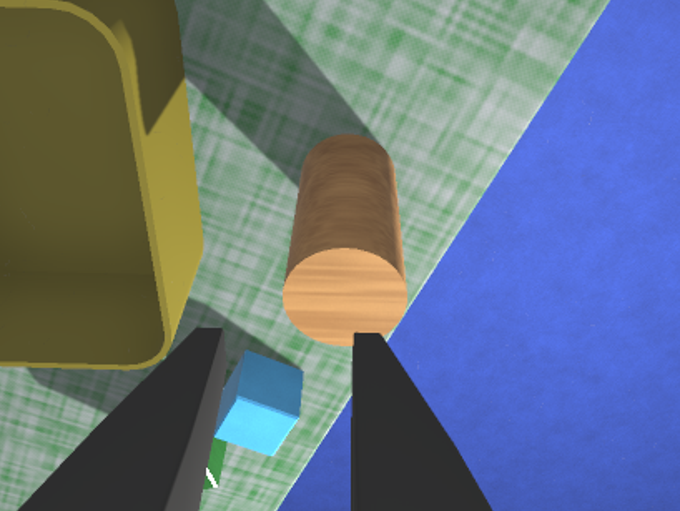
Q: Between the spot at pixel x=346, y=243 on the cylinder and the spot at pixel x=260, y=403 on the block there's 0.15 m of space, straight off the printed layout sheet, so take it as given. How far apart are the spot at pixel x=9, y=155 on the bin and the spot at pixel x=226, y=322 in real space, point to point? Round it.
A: Straight line: 0.13 m.
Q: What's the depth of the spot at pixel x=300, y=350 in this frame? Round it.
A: 0.36 m.
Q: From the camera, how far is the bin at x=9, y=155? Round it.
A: Depth: 0.29 m.
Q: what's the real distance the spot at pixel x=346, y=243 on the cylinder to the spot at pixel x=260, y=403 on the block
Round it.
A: It's 0.15 m.
